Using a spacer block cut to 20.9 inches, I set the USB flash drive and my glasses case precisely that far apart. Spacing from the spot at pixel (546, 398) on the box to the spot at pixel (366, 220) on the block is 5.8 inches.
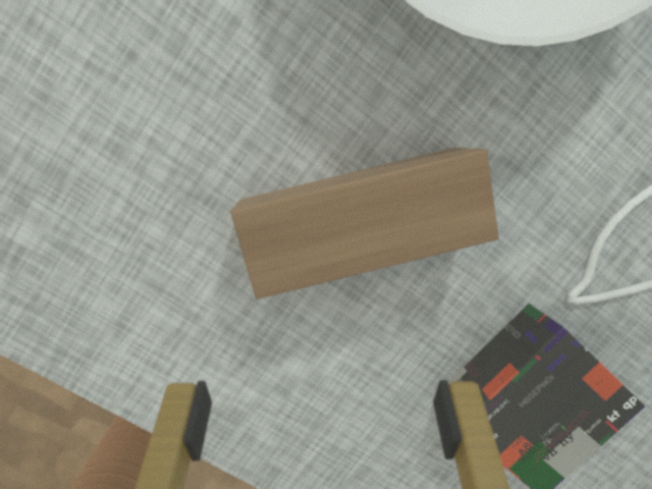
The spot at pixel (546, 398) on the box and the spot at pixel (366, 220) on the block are 5.8 inches apart.
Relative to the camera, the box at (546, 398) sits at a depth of 9.3 inches.
